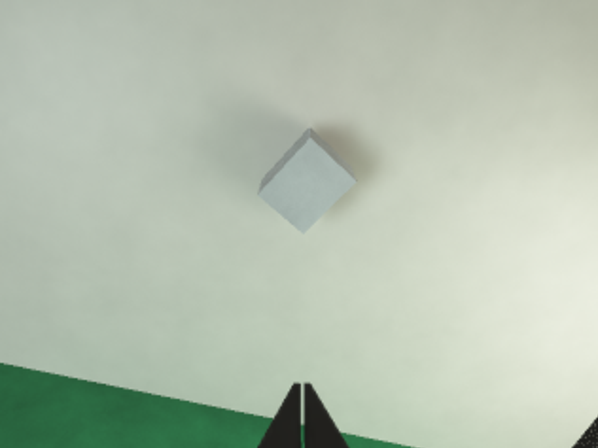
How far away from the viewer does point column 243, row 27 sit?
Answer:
43 cm
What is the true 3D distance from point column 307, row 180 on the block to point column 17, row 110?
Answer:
30 cm
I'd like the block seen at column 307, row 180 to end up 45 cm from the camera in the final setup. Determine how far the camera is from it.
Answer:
43 cm
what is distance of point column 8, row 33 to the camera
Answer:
43 cm
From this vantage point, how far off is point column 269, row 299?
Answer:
54 cm
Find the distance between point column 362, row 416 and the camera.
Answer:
61 cm
